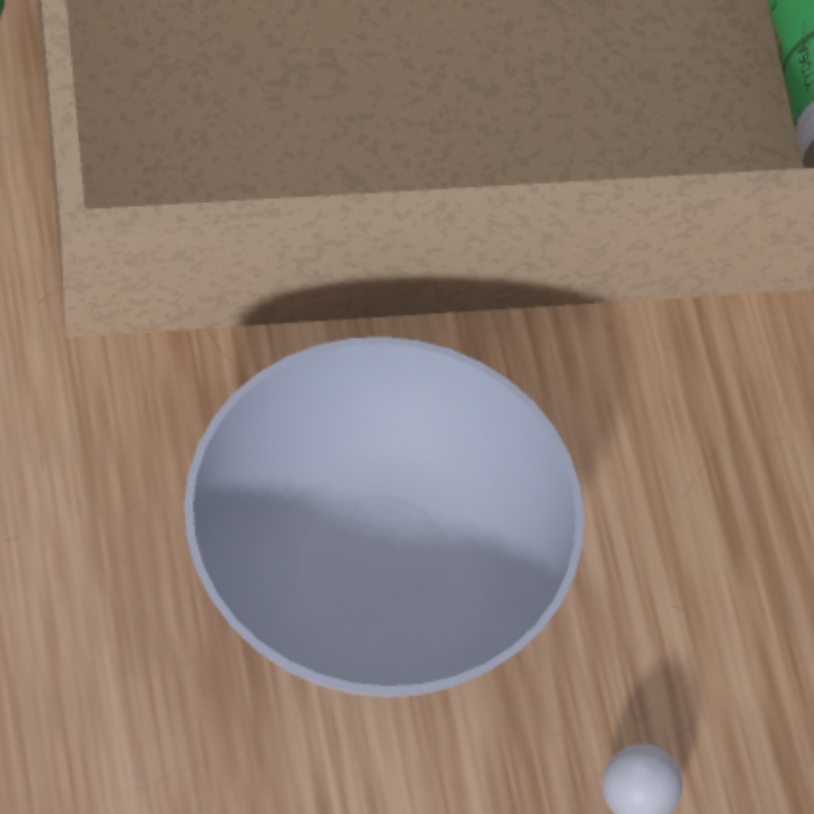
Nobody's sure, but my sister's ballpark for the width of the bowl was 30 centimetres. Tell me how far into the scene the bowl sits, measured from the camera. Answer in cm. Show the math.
True size ≈ 14.0 cm
Endpoints: (250, 381), (519, 649)
Apparent size = √((519 - 250)² + (649 - 381)²) = 380 px
Focal length ≈ 3040 px
Distance = focal length × true size / apparent size = 3040 × 14.0 / 380 = 112.0 cm
